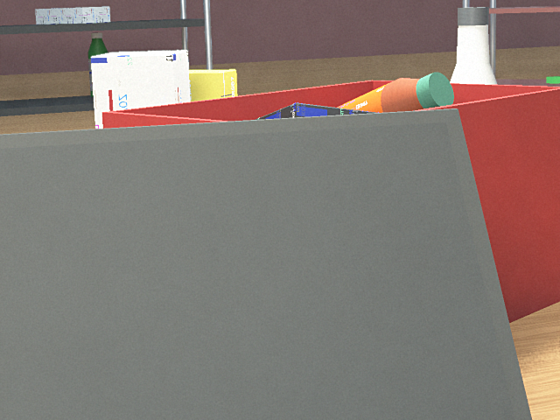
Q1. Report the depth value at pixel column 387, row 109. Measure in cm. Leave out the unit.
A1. 83.1

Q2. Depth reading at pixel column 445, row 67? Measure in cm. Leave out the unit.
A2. 364.5

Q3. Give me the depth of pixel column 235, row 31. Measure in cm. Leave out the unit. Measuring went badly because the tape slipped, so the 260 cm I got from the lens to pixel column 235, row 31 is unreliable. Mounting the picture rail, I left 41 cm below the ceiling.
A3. 435.6

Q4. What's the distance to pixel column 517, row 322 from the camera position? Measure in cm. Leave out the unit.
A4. 78.9

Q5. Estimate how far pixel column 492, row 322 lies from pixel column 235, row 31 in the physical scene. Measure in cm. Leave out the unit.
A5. 391.8

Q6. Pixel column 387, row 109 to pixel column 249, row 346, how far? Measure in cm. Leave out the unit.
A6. 36.9

